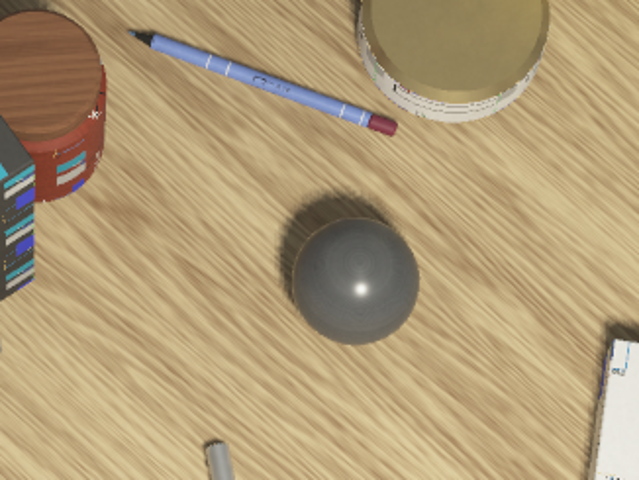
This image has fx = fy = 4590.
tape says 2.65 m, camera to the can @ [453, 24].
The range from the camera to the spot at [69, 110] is 2.54 m.
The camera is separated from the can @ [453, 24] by 2.65 m.
